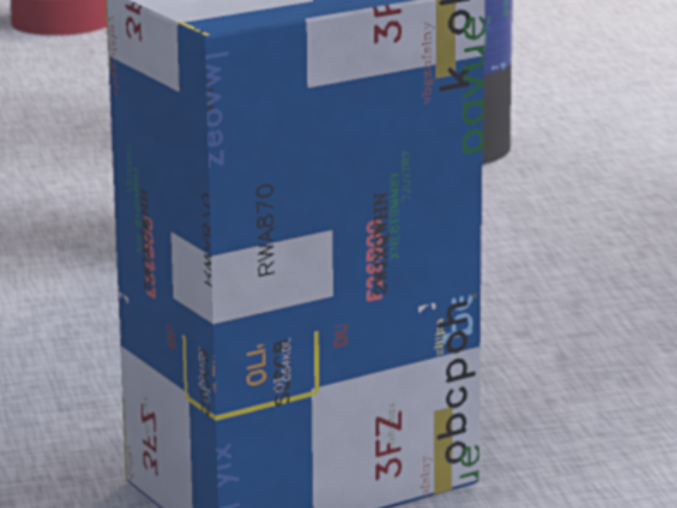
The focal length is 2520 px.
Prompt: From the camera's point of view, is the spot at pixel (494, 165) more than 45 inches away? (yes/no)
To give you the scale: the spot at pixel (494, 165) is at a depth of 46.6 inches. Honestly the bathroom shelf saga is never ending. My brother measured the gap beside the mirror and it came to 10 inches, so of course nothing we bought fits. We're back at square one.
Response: Yes.

